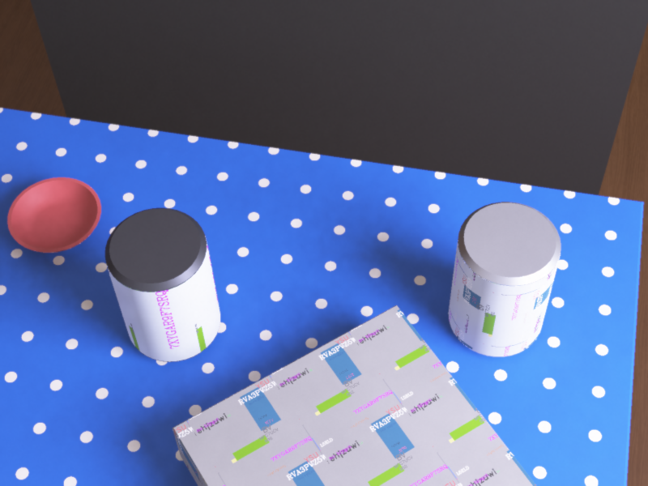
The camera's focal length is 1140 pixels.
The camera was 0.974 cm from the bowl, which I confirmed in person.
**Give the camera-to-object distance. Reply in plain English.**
That 0.974 cm doesn't fit this picture. I'd estimate 0.974 m.

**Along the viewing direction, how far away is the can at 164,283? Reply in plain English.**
About 0.806 m.

